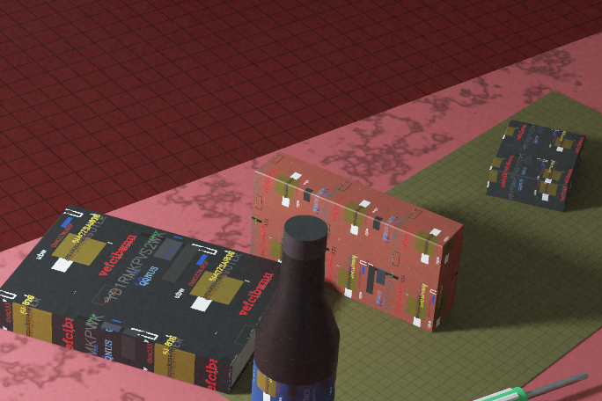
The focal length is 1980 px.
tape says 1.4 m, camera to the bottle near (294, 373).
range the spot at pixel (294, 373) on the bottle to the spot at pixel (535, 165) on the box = 0.49 m
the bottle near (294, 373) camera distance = 1.4 m
